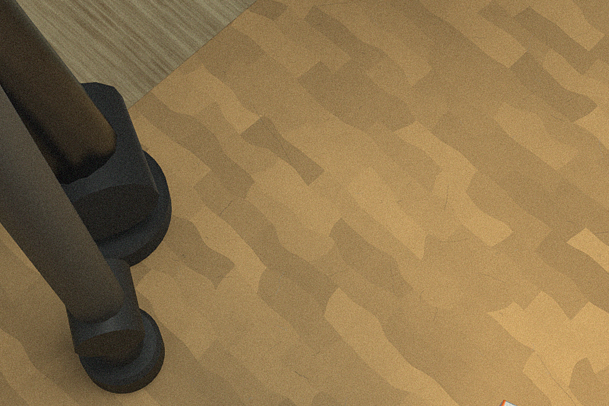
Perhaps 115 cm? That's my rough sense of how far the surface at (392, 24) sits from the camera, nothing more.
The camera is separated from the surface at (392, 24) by 109 cm.
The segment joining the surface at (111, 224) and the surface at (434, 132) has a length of 32 cm.
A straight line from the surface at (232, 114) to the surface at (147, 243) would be 16 cm long.
